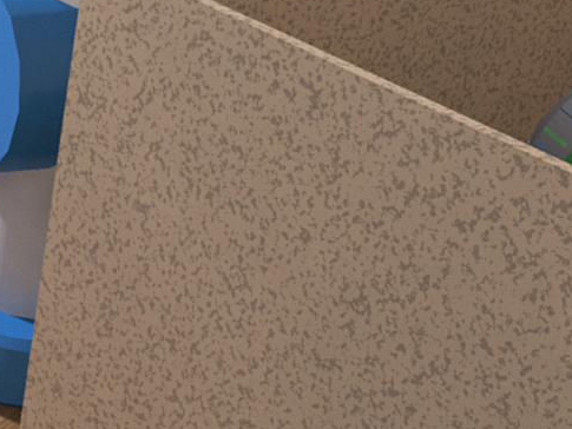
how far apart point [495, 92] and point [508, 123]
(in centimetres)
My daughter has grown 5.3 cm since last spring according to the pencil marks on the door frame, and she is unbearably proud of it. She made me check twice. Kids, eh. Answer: 2.7 cm
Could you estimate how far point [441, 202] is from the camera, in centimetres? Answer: 51.6 cm
